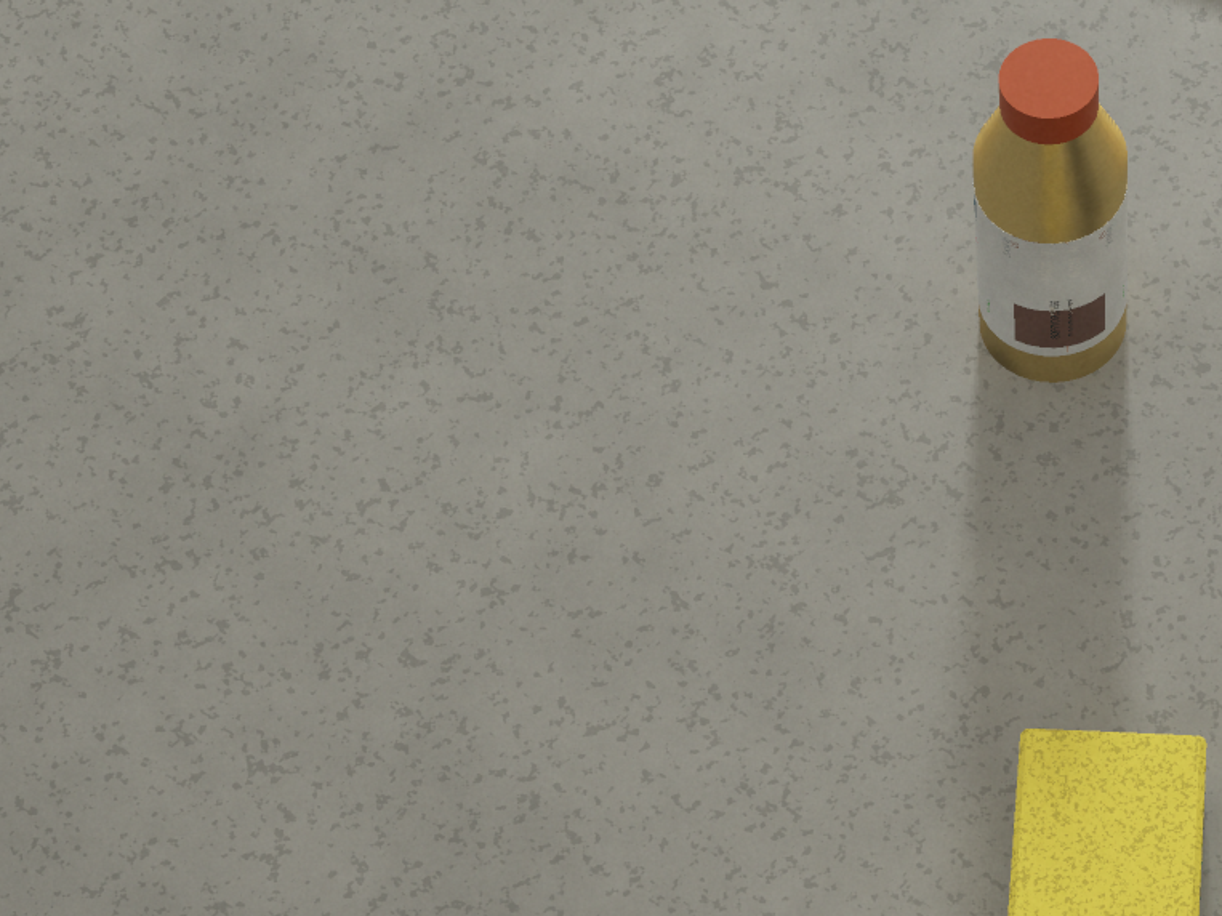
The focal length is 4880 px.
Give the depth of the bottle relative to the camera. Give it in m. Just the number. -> 1.48
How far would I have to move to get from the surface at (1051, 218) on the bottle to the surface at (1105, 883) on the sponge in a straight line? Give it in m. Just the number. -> 0.21
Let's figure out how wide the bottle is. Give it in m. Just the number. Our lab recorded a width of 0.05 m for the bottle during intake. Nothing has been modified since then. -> 0.05
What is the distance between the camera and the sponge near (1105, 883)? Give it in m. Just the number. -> 1.53
